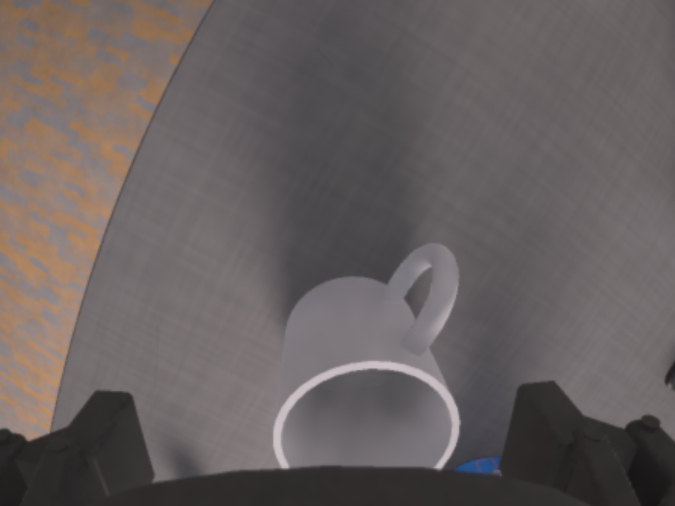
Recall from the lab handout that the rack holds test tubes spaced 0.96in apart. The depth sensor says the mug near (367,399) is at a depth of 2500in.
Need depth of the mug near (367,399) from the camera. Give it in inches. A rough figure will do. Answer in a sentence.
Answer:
2500in can't be right. It looks like about 9in.
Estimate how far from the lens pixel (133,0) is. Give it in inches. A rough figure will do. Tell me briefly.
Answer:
Roughly 35in.
